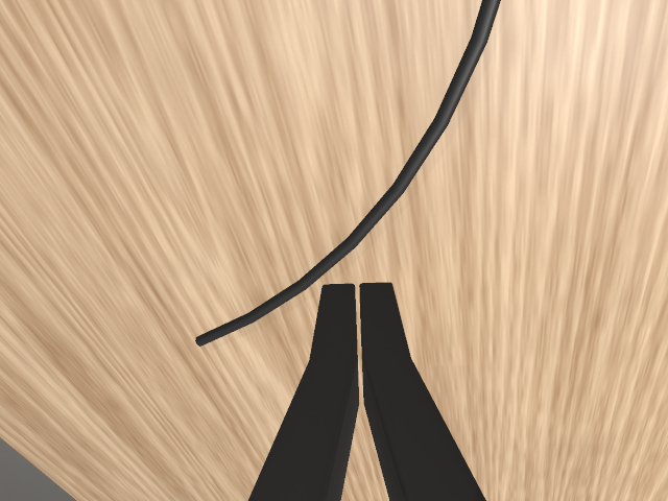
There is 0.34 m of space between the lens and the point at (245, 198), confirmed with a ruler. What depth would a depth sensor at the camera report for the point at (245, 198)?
0.34 m.
